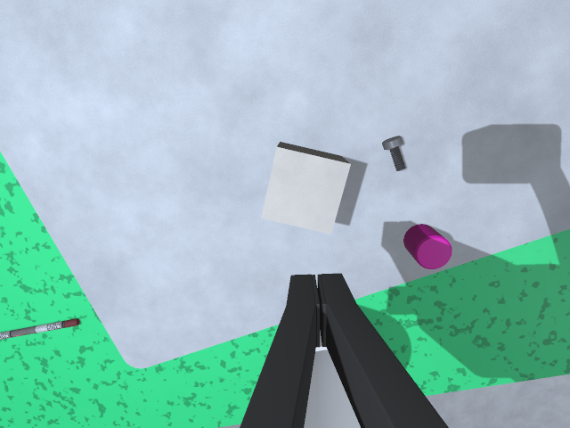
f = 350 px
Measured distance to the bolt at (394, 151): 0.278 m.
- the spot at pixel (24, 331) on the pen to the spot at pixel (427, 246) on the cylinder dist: 0.384 m
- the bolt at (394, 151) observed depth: 0.278 m
